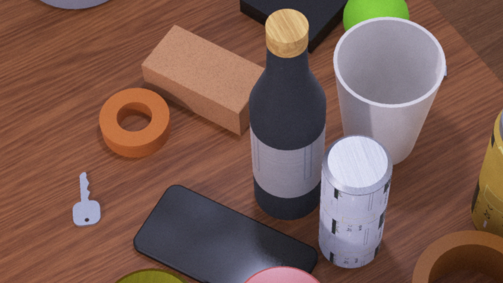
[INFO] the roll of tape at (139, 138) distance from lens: 0.94 meters
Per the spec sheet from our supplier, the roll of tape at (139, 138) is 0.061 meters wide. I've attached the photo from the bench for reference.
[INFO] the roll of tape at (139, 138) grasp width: 0.061 meters
